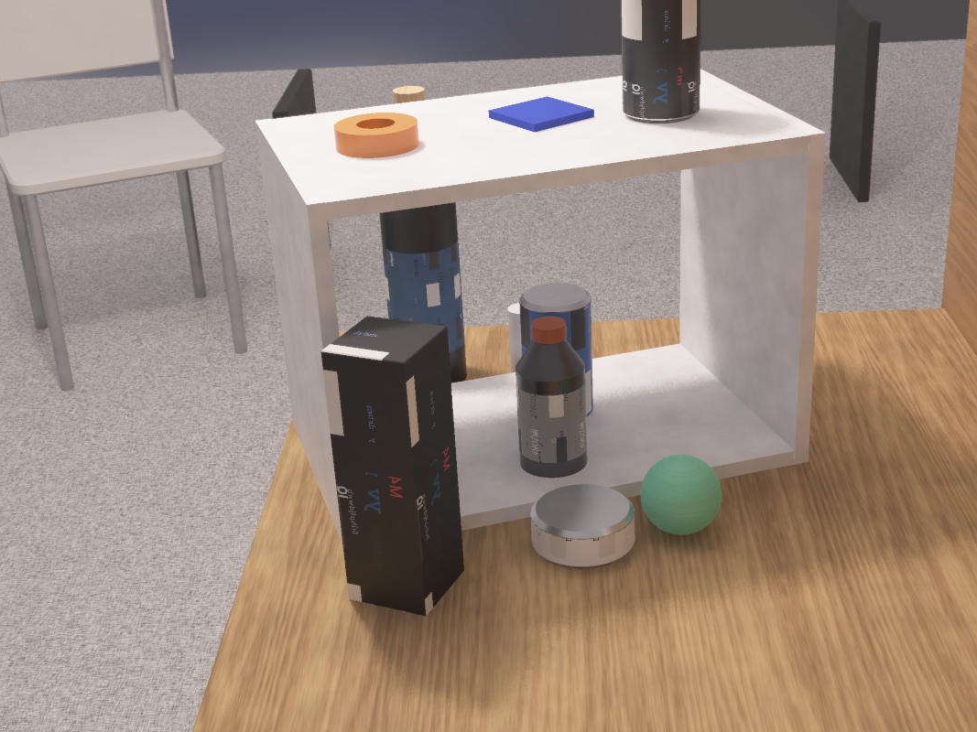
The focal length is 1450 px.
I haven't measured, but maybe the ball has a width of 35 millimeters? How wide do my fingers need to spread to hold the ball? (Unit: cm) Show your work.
Depth ≈ 118.3 cm
Edge pixels: (641, 494), (721, 494)
Span in pixels = 721 - 641 = 80 px
Actual span = depth * span in pixels / focal length = 118.3 * 80 / 1450 = 6.5 cm
